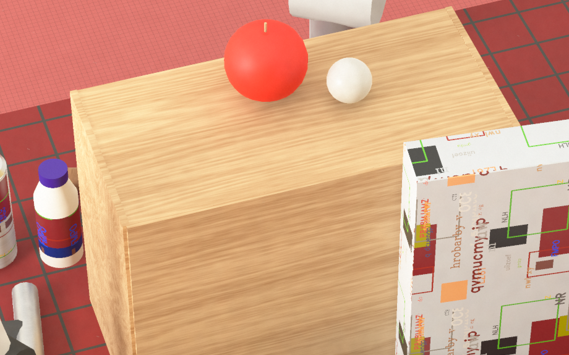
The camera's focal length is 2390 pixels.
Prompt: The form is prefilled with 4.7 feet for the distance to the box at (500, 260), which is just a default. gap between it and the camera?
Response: about 7.3 feet

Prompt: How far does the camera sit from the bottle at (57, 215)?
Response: about 8 feet

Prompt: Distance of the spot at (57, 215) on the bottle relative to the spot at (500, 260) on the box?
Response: about 1.6 feet

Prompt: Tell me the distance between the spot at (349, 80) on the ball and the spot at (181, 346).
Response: about 1 foot

